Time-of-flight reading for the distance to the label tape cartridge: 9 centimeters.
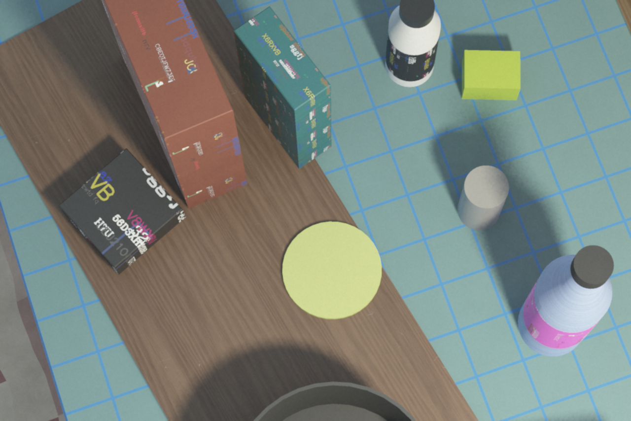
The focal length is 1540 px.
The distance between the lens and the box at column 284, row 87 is 125 centimeters.
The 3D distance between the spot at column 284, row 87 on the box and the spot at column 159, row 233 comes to 21 centimeters.
